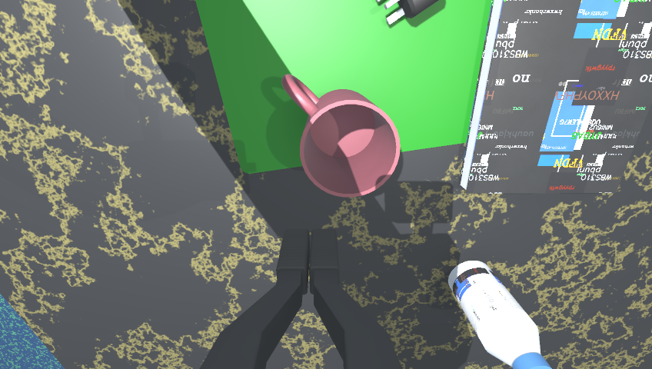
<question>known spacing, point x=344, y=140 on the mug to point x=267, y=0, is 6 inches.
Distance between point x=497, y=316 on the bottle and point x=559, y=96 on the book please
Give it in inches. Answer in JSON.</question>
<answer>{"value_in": 9.1}</answer>
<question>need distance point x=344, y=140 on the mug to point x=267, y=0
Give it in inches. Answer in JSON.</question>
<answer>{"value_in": 6}</answer>
